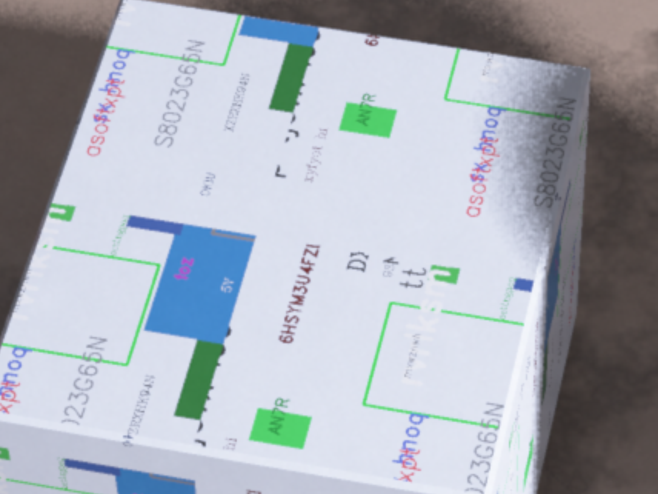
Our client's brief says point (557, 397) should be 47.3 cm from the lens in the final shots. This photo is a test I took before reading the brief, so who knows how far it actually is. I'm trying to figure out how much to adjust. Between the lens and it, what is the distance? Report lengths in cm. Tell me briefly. The camera is separated from point (557, 397) by 50.3 cm.
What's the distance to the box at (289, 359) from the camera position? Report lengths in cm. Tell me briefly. The camera is separated from the box at (289, 359) by 43.7 cm.
